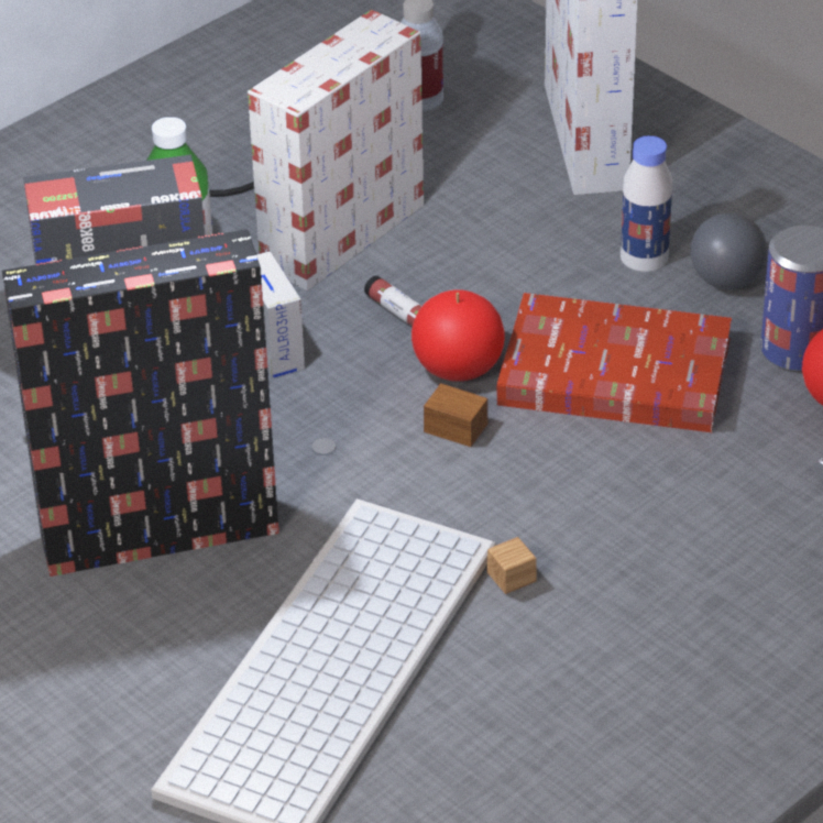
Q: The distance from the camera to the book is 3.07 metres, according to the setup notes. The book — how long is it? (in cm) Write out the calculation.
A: Depth = 307.0 cm (as stated)
Endpoints: (507, 348), (722, 375)
Apparent size = √((722 - 507)² + (375 - 348)²) = 217 px
Focal length ≈ 2770 px
Actual size = depth · apparent size / focal length = 307.0 · 217 / 2770 = 24.1 cm
